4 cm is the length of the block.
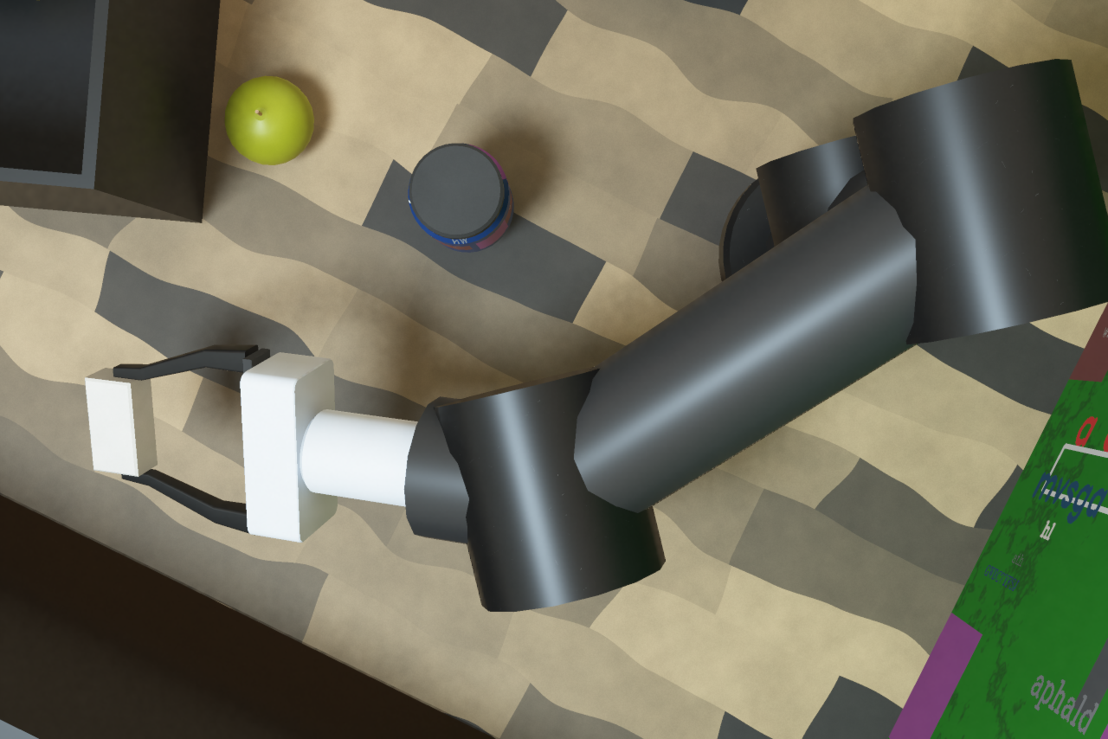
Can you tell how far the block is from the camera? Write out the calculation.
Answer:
Real size = 4.0 cm (your figure)
Edges: (117, 377), (125, 474)
Size in pixels = √((125 − 117)² + (474 − 377)²) = 97 px
Focal length ≈ 1350 px
Distance from the camera = focal length × real size ÷ size in pixels = 1350 × 4.0 ÷ 97 = 55.7 cm
